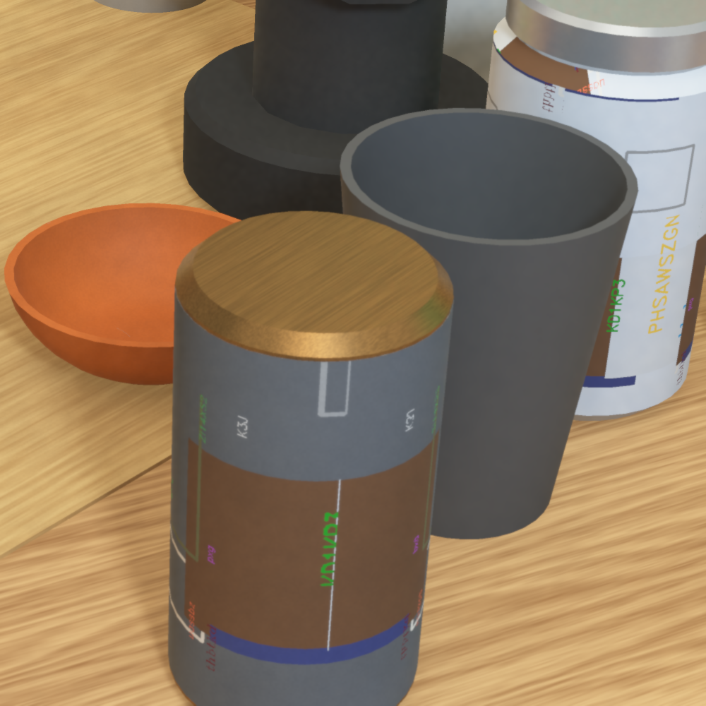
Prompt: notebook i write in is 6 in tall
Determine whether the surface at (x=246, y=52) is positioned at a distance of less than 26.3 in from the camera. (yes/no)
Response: no

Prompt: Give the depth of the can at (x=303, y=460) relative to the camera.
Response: approx. 19.3 in

